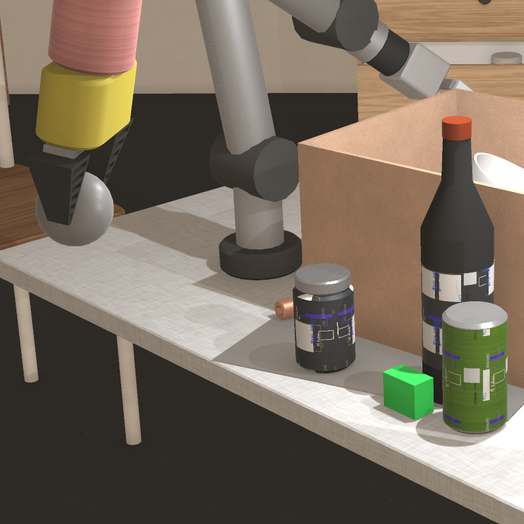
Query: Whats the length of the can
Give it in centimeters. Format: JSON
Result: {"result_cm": 13}
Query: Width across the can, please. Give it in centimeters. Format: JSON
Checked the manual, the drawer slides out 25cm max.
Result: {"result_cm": 6}
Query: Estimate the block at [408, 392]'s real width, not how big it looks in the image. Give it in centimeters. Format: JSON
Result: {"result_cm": 5}
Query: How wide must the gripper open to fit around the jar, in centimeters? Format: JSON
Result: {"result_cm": 7}
